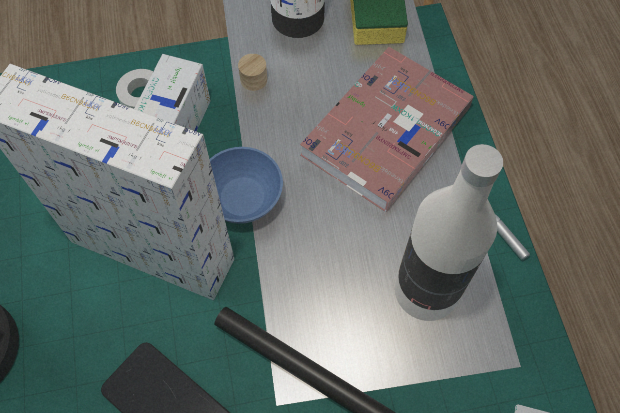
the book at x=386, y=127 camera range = 0.891m
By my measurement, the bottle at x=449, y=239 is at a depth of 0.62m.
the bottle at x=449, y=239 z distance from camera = 0.62m
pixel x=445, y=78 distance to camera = 0.952m
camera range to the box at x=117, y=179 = 0.593m
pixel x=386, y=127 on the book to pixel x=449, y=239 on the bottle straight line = 0.294m
